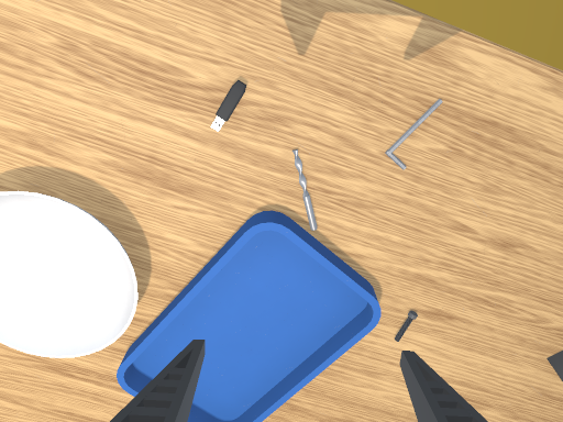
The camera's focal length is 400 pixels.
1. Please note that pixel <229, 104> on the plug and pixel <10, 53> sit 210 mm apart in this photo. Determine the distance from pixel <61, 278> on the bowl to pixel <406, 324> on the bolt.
411 mm
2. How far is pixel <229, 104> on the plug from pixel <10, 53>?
210 mm
